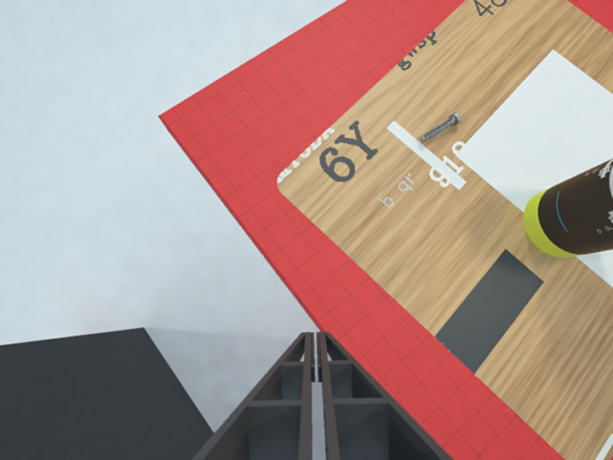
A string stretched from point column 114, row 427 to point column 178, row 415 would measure 210 mm.
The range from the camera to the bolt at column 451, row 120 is 259 mm.
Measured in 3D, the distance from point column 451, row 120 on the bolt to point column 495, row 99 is 50 mm.
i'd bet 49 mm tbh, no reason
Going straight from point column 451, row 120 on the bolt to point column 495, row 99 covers 50 mm.
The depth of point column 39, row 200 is 886 mm.
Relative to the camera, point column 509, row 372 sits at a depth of 224 mm.
